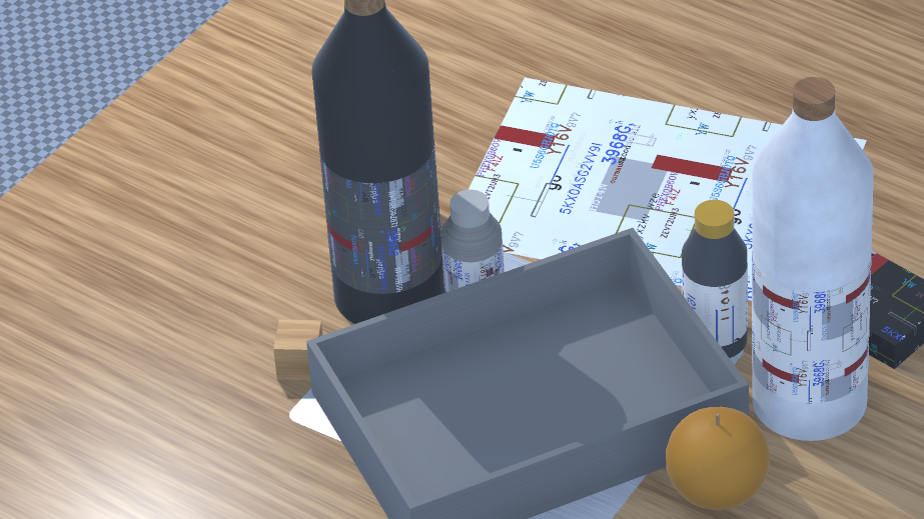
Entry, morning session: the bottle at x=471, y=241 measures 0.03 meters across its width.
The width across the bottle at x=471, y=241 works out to 0.03 meters.
